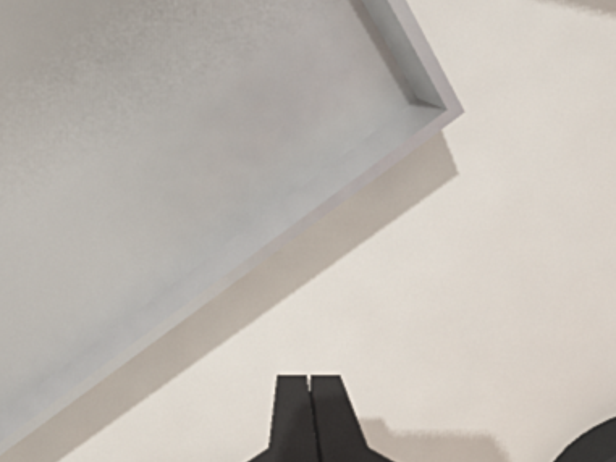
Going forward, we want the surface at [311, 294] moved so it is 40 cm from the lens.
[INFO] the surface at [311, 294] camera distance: 19.7 cm
